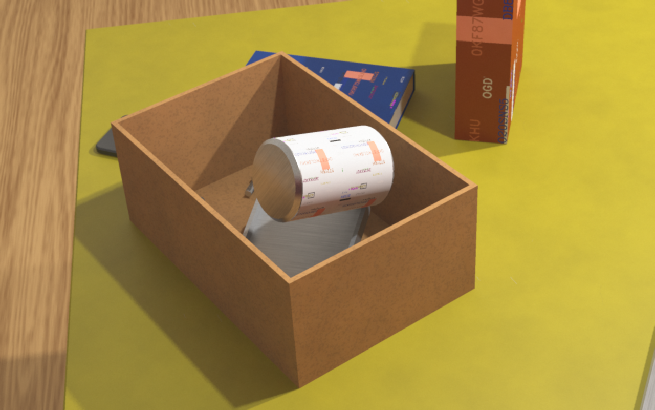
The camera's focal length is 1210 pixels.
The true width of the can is 2.9 inches.
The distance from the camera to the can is 40.8 inches.
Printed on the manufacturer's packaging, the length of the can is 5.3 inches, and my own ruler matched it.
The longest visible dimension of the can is 5.3 inches.
